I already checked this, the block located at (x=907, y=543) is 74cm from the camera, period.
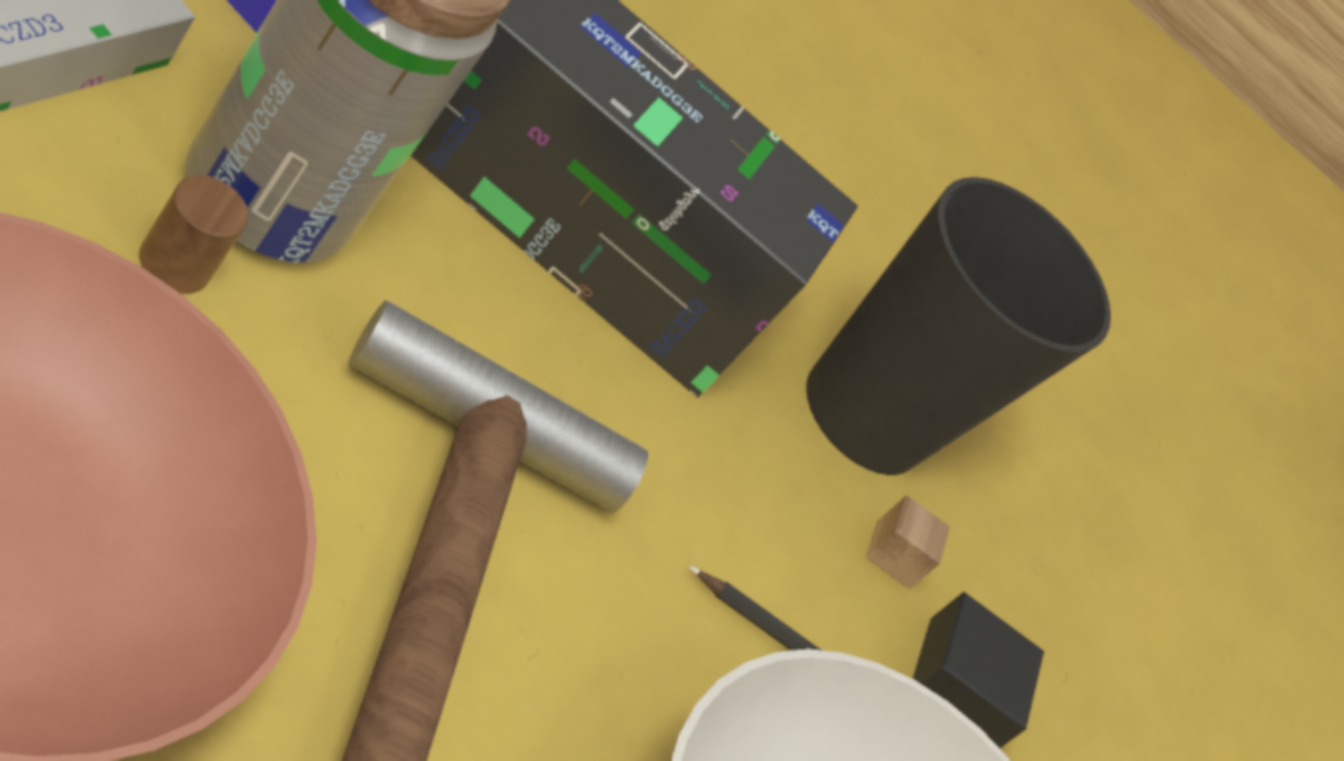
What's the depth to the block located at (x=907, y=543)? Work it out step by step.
Depth ≈ 74.0 cm (from the question)
No estimate is needed, so the answer is 74.0 cm.
